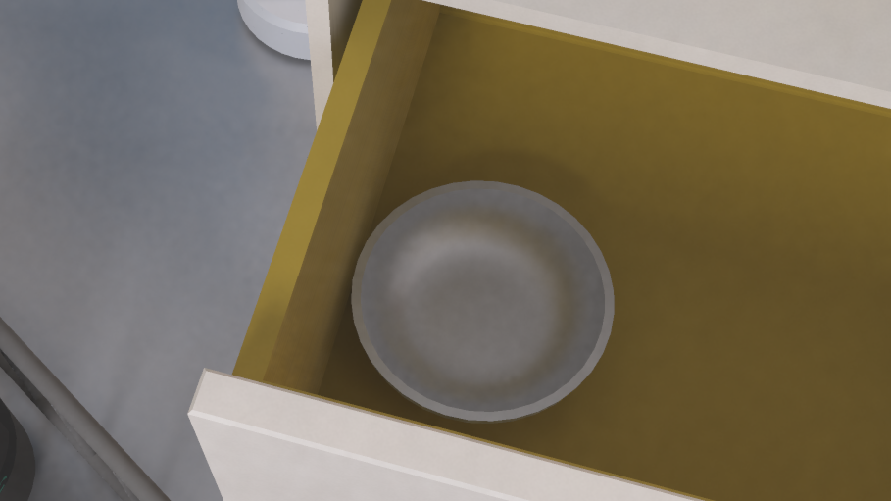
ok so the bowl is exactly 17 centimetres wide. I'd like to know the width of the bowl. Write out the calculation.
Actual size = 17.0 cm (your figure)
Answer: 17.0 cm
